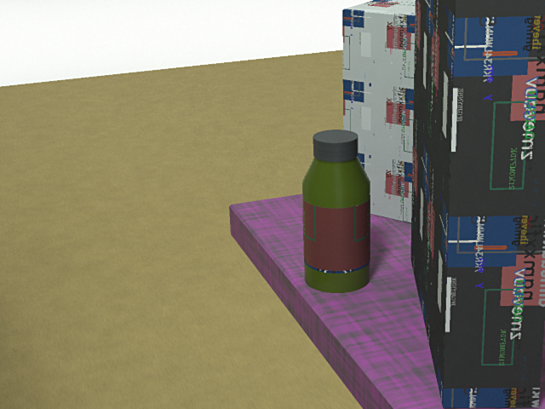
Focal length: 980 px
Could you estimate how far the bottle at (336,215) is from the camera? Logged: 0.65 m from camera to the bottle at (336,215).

0.65 m

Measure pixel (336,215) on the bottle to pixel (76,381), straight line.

around 1.631 m

